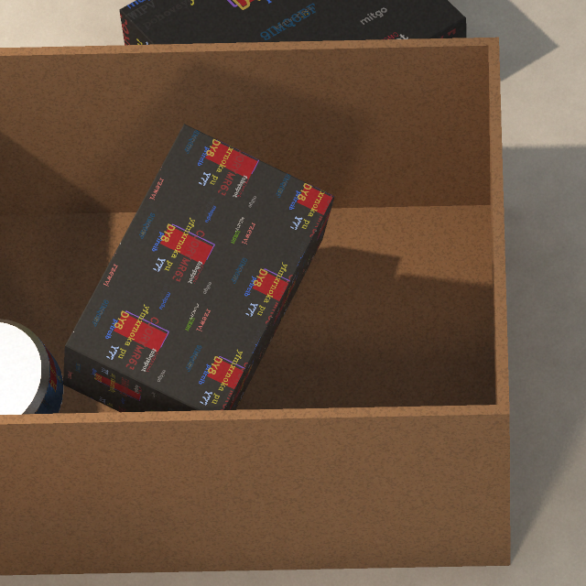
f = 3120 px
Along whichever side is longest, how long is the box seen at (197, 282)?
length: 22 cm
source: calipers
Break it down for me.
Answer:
True size = 22.0 cm (given)
So the length is 22.0 cm.
